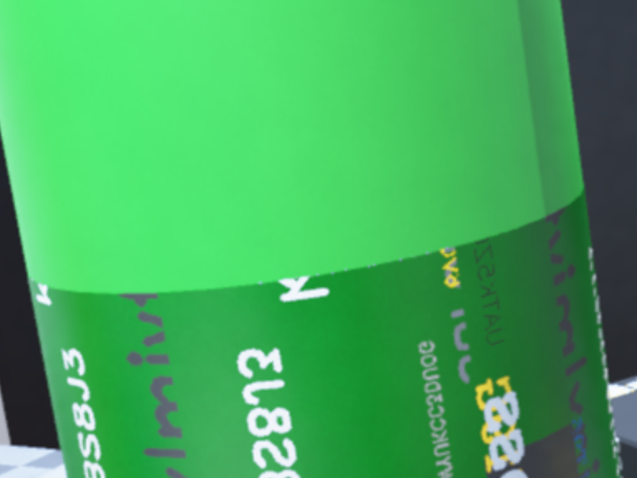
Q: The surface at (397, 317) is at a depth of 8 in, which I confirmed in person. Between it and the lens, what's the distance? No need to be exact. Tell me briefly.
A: The camera is 8 in from the surface at (397, 317).
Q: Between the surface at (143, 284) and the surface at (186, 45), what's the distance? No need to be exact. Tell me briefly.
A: I get 1 in.
